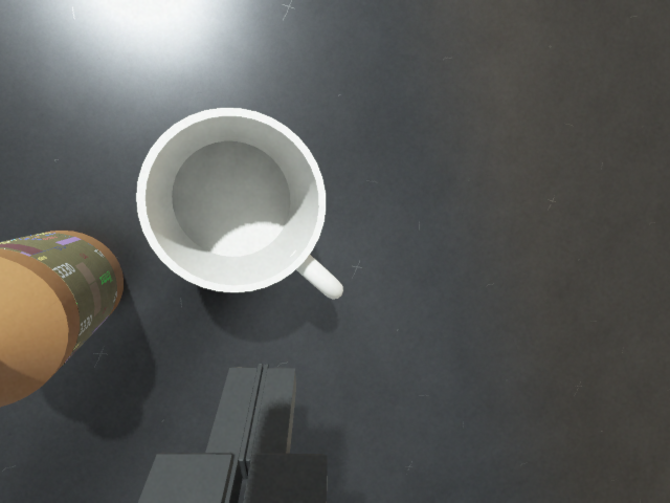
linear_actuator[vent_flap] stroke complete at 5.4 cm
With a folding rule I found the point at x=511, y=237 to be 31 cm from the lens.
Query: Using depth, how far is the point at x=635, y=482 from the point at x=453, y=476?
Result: It comes to 21.6 cm.
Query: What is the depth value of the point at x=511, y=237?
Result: It's 31 cm away.
